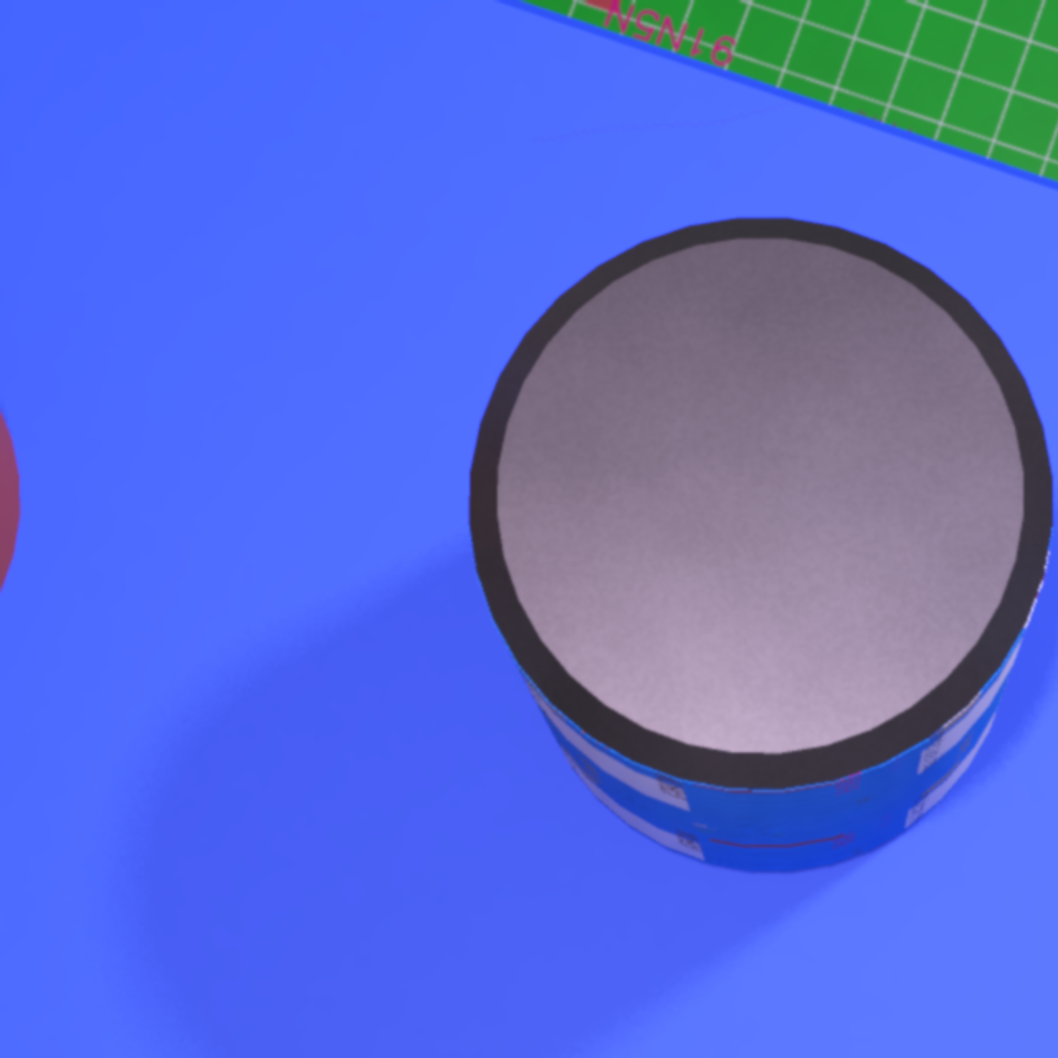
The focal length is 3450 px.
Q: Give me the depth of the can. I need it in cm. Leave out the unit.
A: 43.1
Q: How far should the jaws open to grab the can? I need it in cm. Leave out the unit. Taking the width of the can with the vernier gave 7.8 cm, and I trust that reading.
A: 7.8
